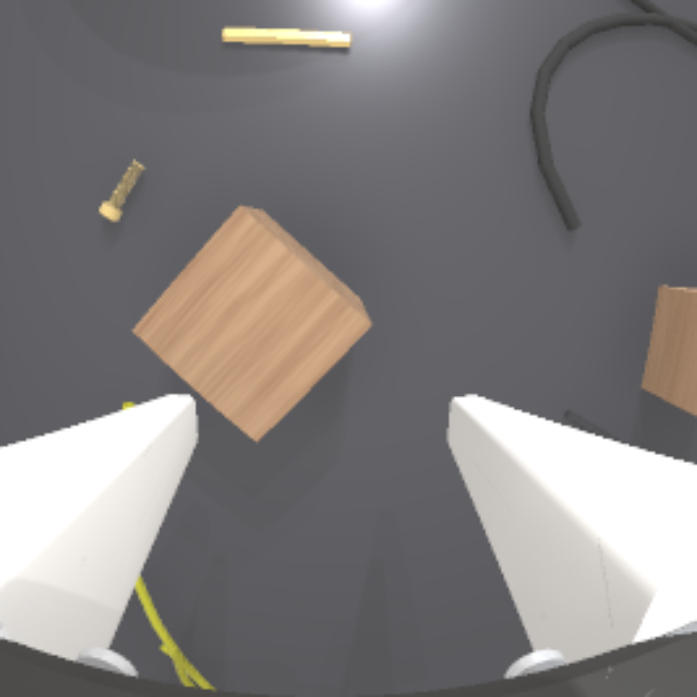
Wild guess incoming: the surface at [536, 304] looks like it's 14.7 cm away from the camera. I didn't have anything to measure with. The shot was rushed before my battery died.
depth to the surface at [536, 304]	20.1 cm
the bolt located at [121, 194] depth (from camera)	17.5 cm
